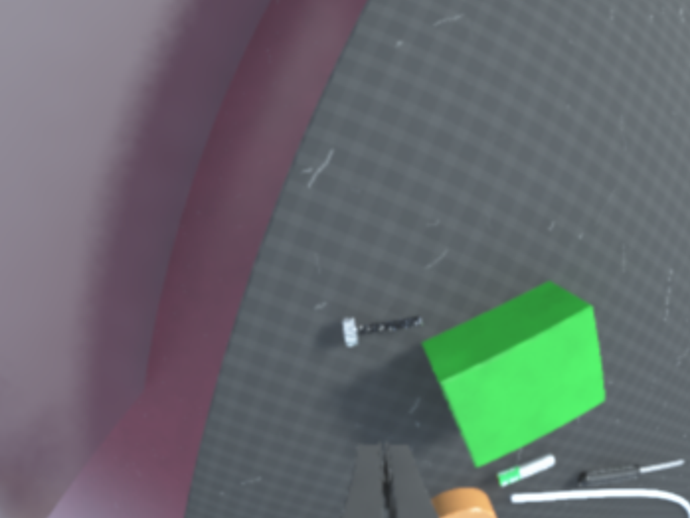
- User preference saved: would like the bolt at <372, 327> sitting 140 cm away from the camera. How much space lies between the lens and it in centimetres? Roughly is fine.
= 19
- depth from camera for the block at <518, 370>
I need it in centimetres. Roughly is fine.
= 16
